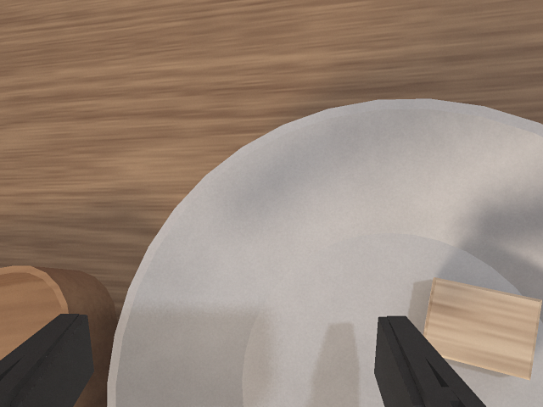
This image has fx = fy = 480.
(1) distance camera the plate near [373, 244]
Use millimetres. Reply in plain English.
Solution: It's 149 mm away.
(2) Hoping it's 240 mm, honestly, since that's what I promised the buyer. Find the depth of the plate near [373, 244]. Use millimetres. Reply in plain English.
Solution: Approximately 149 mm.
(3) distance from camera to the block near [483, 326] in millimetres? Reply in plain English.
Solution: 125 mm, roughly.
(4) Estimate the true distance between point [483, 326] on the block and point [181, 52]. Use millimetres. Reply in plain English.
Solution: roughly 144 mm
